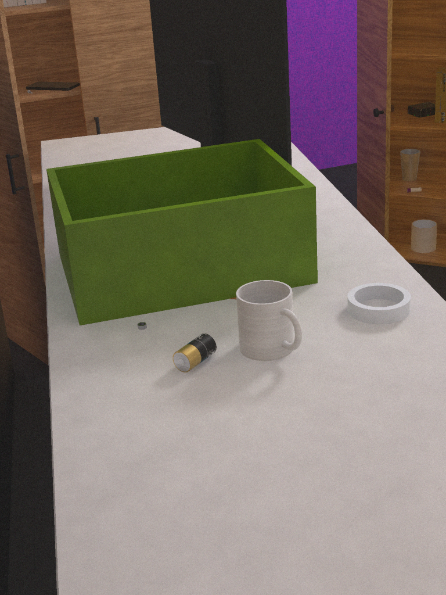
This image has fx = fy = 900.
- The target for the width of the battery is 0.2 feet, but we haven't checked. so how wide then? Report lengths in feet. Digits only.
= 0.1
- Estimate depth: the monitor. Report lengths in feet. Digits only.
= 5.9
